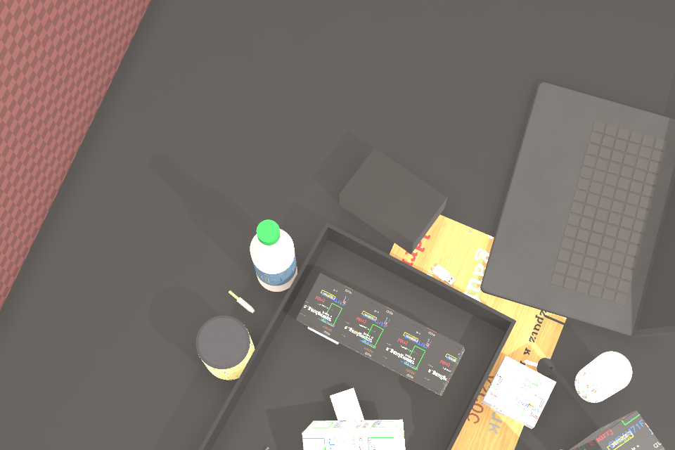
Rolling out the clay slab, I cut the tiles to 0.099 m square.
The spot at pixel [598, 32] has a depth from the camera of 1.9 m.
